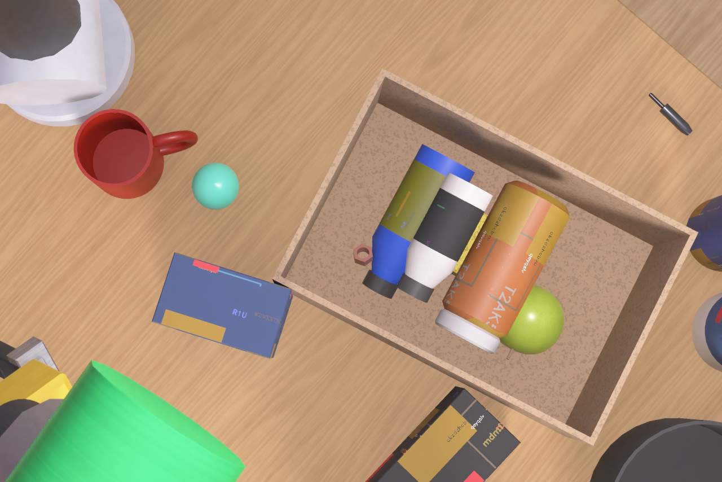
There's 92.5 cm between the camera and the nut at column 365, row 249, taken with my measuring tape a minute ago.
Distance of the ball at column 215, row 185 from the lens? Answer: Relative to the camera, the ball at column 215, row 185 sits at a depth of 93.3 cm.
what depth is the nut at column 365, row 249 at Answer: The distance from the camera to the nut at column 365, row 249 is 92.5 cm.
